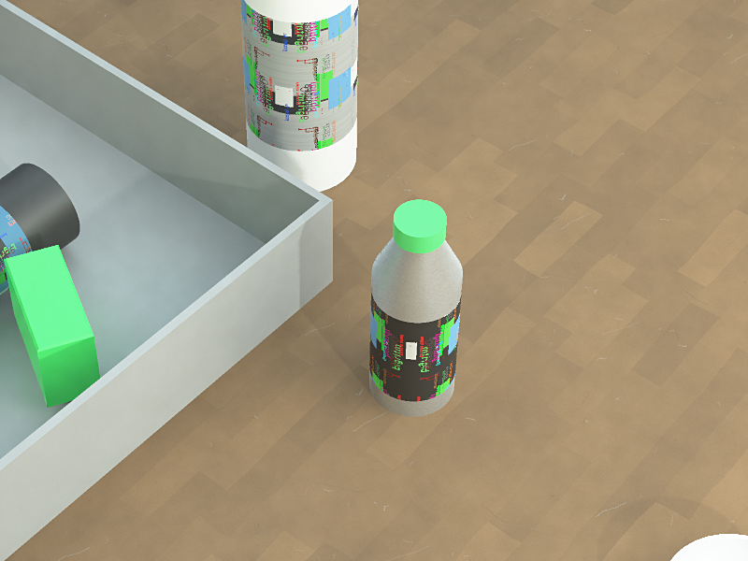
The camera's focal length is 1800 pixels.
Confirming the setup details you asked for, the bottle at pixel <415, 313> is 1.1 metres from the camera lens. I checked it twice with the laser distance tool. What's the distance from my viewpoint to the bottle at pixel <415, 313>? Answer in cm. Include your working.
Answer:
Distance ~ 110.0 cm (given)
No estimate is needed, so the answer is 110.0 cm.
